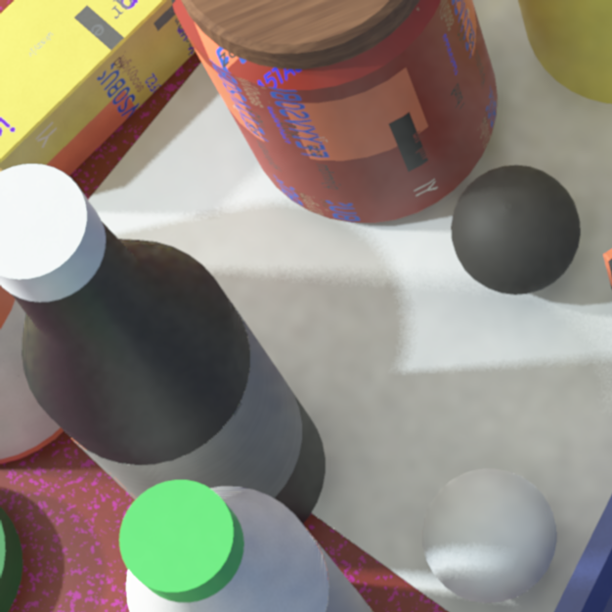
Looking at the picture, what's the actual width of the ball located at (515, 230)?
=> 0.042 metres wide.
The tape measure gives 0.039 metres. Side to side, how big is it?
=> 0.039 metres wide.
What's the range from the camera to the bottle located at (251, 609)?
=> 0.625 metres.
